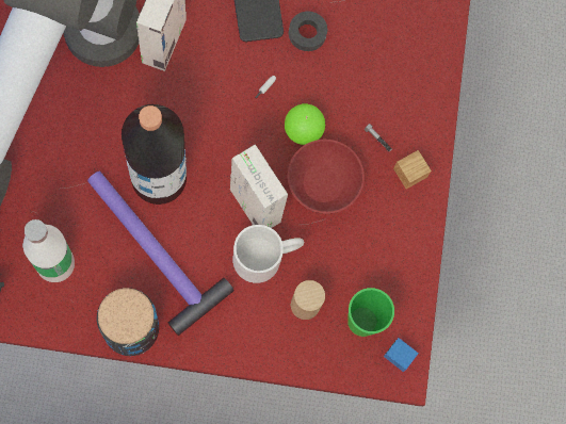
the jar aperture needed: 0.08 m
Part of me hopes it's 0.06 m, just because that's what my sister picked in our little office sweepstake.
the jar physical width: 0.08 m
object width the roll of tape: 0.06 m
